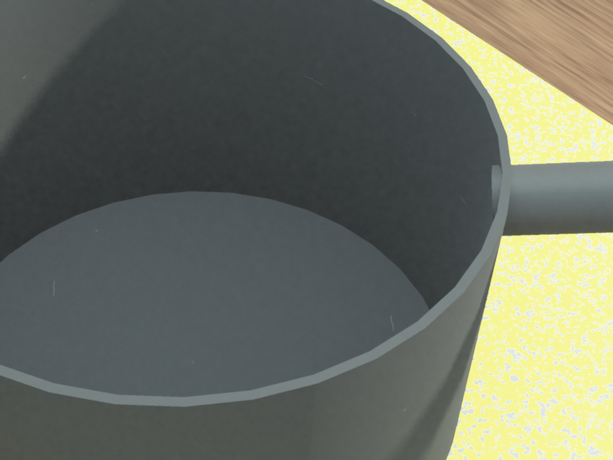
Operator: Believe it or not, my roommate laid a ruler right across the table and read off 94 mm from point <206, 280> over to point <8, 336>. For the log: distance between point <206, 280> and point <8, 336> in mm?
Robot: 94 mm
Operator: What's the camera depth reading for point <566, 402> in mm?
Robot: 581 mm
